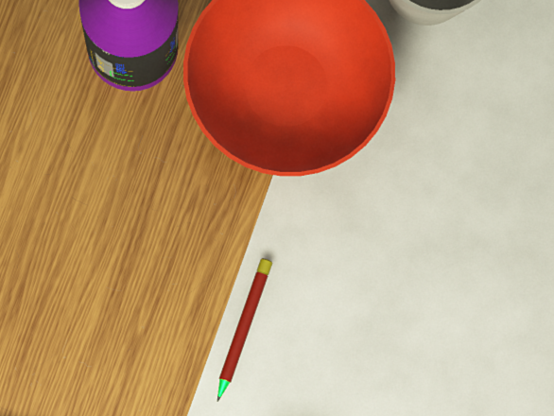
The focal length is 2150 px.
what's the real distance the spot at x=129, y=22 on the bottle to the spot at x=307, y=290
approx. 0.26 m
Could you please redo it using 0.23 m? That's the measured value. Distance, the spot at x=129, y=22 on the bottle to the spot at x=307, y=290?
0.23 m
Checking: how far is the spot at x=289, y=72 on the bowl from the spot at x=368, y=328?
approx. 0.17 m
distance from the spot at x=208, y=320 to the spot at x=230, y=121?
approx. 0.13 m
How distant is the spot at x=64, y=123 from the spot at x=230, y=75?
approx. 0.11 m
